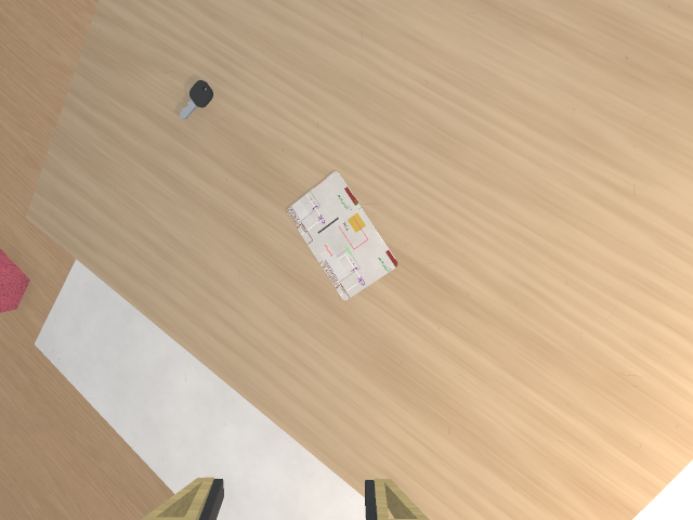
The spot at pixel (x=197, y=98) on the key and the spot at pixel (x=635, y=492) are 431 millimeters apart.
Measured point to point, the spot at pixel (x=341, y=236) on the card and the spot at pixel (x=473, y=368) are 137 millimeters apart.
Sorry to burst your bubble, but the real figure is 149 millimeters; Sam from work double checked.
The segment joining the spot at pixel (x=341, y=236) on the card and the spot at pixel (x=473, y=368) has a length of 149 millimeters.
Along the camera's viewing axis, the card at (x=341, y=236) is 410 millimeters out.
